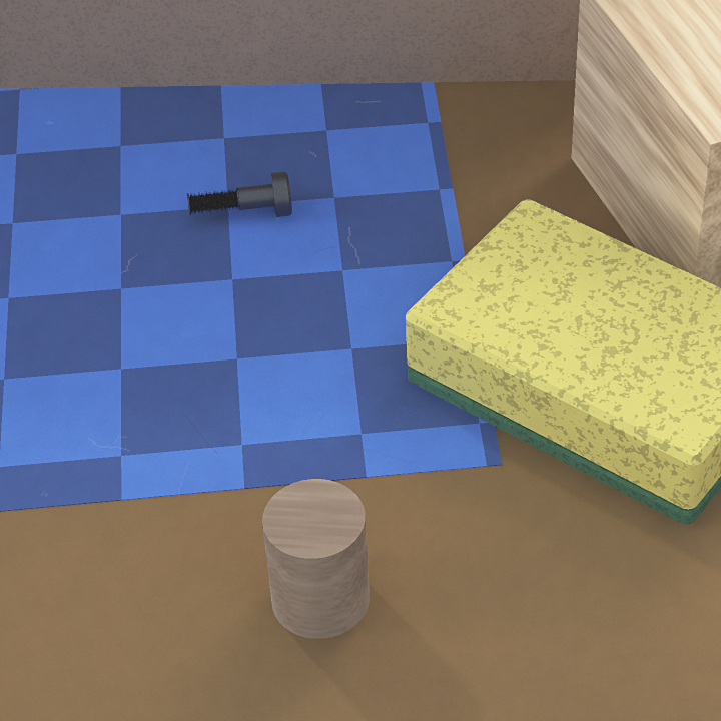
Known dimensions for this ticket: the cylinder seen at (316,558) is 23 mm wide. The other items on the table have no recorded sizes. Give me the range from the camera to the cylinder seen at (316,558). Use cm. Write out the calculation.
True size = 2.3 cm (from the question)
Edges: (268, 561), (367, 555)
Size in the image = √((367 - 268)² + (561 - 555)²) = 99 px
Focal length ≈ 1950 px
Depth = focal length × true size / size in the image = 1950 × 2.3 / 99 = 45.3 cm
